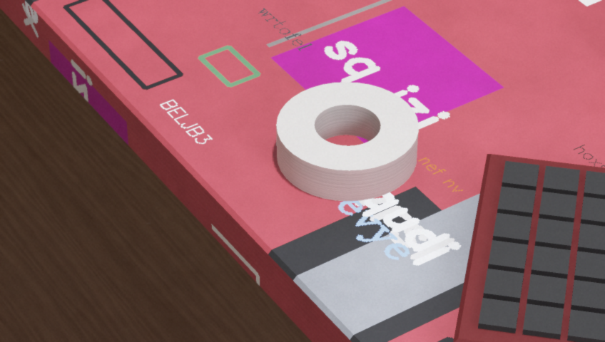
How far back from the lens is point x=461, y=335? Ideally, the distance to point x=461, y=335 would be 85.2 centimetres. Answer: 78.2 centimetres.
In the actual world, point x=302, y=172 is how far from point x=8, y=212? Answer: Approximately 141.1 centimetres.
